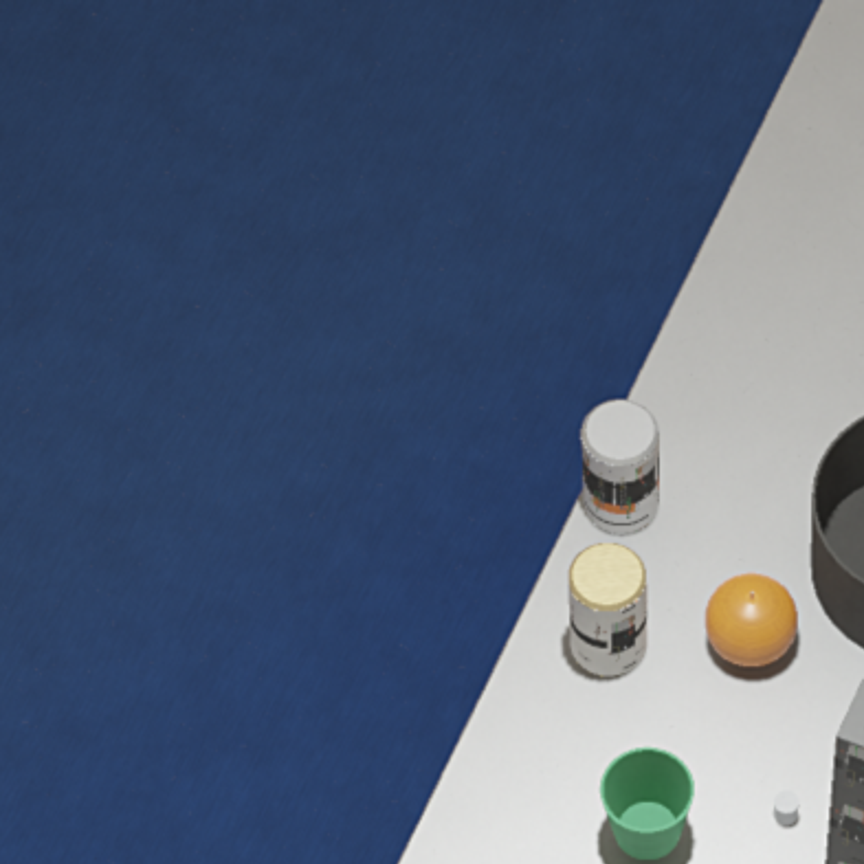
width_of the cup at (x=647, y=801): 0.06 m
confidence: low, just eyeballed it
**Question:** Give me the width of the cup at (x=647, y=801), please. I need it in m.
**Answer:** Roughly 0.07 m.

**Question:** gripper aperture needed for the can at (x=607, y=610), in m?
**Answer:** Roughly 0.06 m.

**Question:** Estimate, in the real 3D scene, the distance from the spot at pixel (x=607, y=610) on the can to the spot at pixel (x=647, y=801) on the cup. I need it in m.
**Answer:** Roughly 0.17 m.

